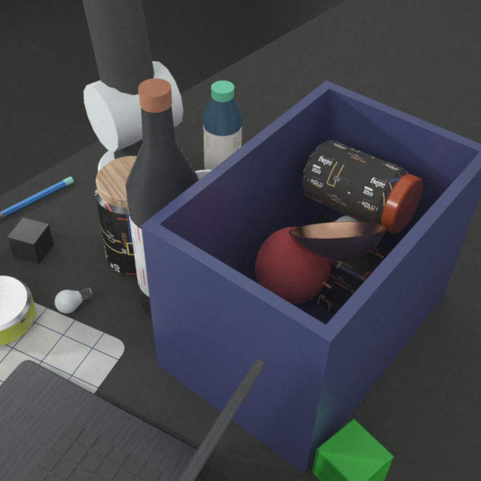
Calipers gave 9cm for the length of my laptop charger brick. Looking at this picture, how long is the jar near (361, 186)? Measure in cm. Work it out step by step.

Depth ≈ 73.9 cm
Edges: (306, 164), (415, 208)
Size in the image = √((415 - 306)² + (208 - 164)²) = 118 px
Focal length ≈ 690 px
True size = depth × size in the image / focal length = 73.9 × 118 / 690 = 12.6 cm
